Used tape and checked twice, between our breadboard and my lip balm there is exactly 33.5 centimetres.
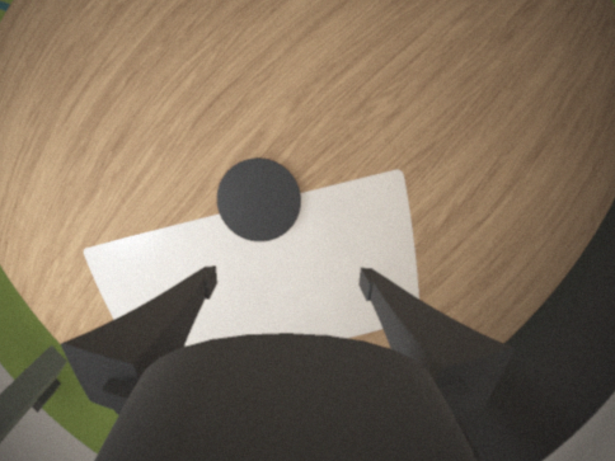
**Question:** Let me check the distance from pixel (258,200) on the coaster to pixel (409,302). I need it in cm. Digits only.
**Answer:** 21.6

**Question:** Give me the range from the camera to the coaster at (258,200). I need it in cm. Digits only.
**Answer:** 29.1

